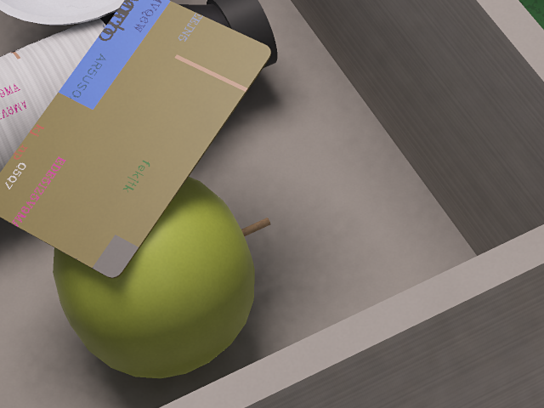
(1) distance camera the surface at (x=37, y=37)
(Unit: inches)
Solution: 24.4
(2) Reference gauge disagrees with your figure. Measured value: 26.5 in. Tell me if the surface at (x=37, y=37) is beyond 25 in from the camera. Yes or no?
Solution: yes
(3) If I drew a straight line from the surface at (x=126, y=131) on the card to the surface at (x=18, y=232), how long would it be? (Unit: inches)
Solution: 3.7
